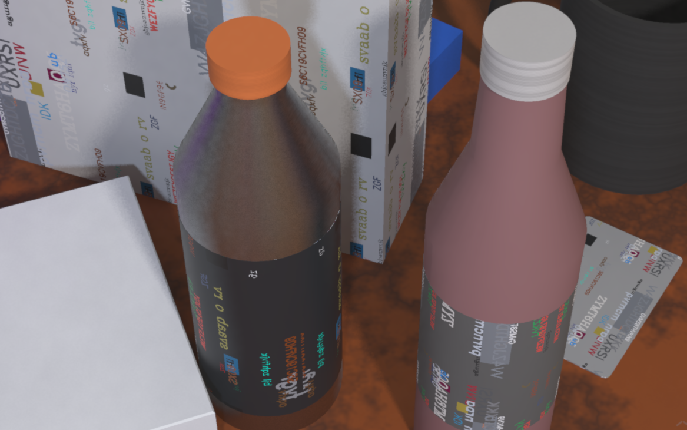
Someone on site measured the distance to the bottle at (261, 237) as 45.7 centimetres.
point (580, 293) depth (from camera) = 58.8 centimetres
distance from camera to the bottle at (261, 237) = 45.7 centimetres
